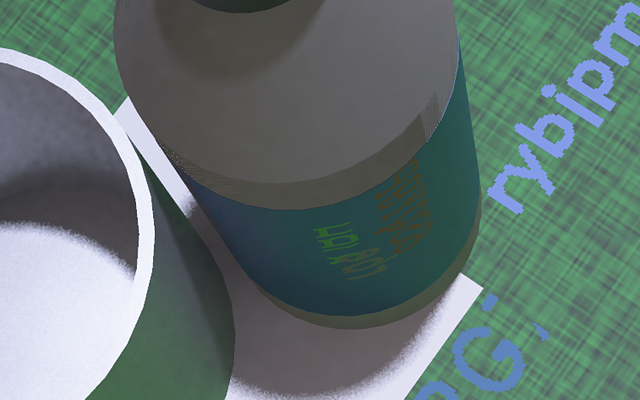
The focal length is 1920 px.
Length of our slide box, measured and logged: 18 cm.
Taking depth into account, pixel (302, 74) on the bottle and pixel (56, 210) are 16.2 cm apart.
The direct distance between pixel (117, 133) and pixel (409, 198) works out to 5.8 cm.
